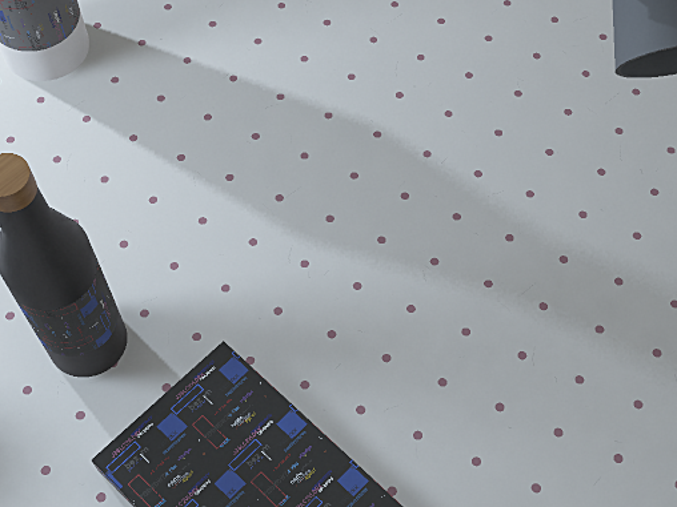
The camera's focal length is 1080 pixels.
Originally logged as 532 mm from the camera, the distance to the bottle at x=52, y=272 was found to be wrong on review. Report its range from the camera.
around 680 mm
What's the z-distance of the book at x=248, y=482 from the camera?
around 748 mm
